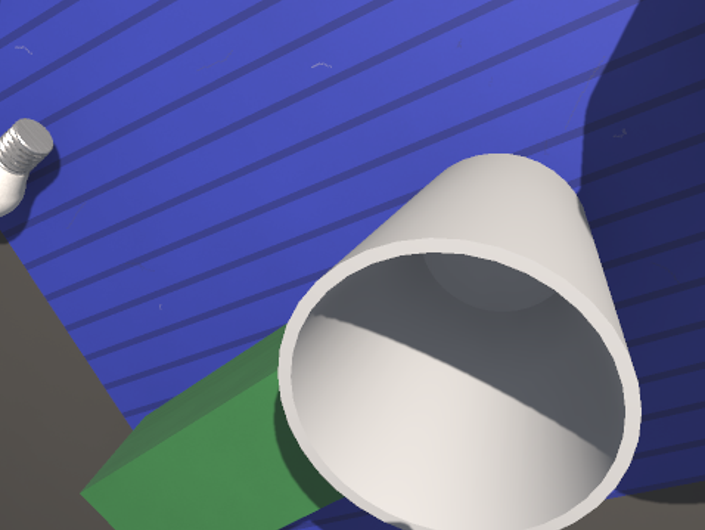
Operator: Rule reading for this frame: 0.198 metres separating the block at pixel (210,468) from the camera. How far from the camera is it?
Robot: 0.198 metres from the camera.
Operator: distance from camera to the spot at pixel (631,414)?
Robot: The depth is 0.12 metres.
